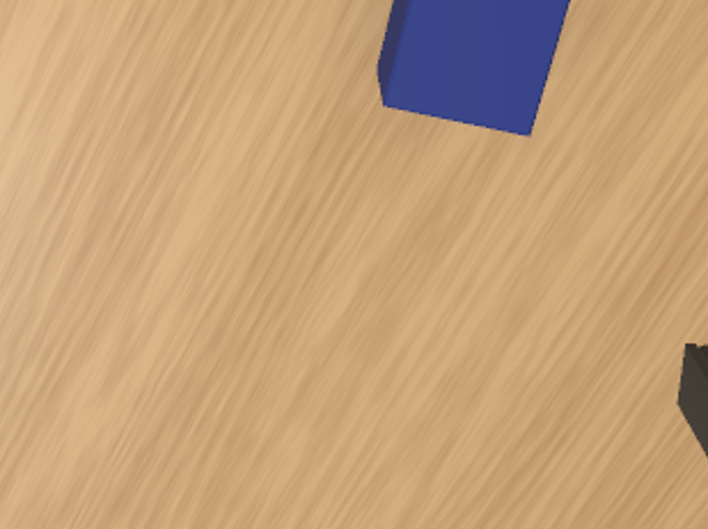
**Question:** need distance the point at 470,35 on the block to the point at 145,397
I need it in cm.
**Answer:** It comes to 11.7cm.

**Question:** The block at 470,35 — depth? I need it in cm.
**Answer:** Looks like 22.1cm.

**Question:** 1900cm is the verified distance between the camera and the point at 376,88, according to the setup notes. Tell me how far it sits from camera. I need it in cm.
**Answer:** That 1900cm doesn't fit this picture. I'd estimate 25.4cm.

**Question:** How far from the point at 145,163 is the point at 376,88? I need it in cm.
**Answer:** Around 5.2cm.

